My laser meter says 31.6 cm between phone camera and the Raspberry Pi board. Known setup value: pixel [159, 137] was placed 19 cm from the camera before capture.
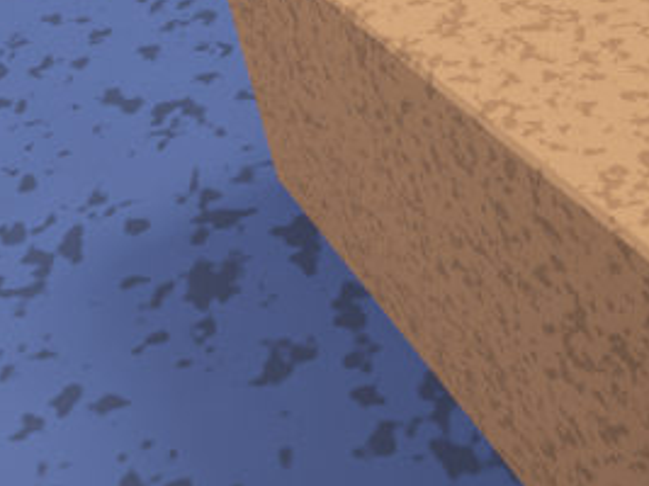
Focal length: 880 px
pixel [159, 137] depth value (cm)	19
